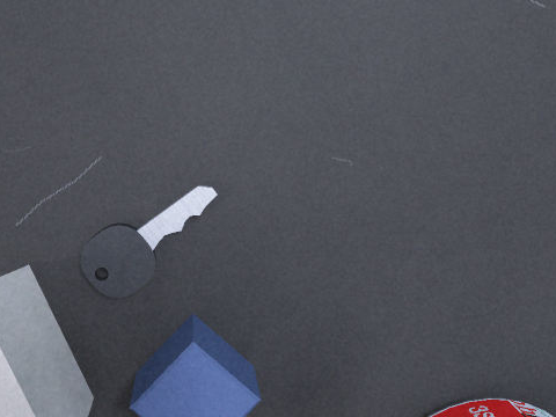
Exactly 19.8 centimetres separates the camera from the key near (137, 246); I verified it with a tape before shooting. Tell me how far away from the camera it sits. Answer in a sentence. The distance from the camera to the key near (137, 246) is 19.8 centimetres.
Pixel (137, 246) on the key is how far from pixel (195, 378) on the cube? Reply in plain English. Straight-line distance, pixel (195, 378) on the cube to pixel (137, 246) on the key: 4.1 centimetres.
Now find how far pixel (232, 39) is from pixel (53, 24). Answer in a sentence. The vector from pixel (53, 24) to pixel (232, 39) has a length of 4.9 centimetres.
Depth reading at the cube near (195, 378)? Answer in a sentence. Seen from the camera, the cube near (195, 378) lies at a depth of 18.5 centimetres.
